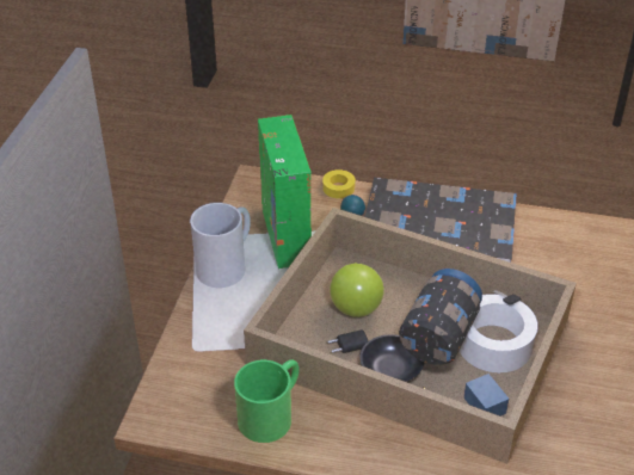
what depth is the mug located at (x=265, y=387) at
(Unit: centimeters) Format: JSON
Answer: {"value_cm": 144}
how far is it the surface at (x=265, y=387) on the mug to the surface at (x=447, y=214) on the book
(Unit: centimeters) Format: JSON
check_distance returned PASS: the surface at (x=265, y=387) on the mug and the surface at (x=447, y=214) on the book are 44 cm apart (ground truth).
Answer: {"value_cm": 44}
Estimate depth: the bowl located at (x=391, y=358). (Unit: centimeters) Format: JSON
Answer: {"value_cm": 138}
